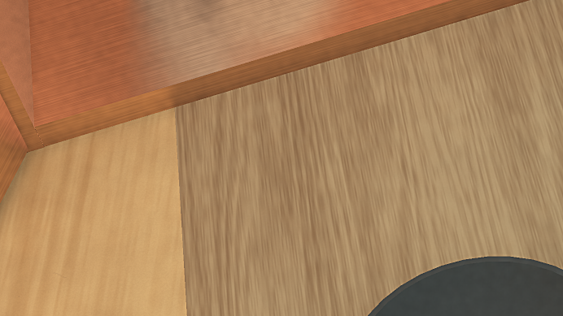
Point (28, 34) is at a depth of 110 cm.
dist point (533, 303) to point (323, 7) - 28.8 cm
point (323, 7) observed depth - 104.1 cm
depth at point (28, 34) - 110 cm
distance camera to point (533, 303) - 83.2 cm
